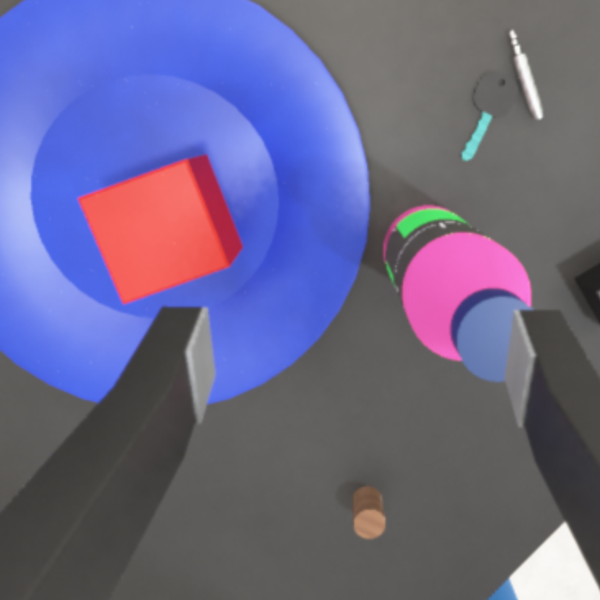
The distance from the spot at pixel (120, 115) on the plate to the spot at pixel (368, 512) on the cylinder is 26.6 cm.
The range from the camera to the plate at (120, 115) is 36.5 cm.
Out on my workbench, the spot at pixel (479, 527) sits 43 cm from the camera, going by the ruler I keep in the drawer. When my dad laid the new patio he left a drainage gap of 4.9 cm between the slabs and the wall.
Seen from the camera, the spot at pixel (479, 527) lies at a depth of 43 cm.
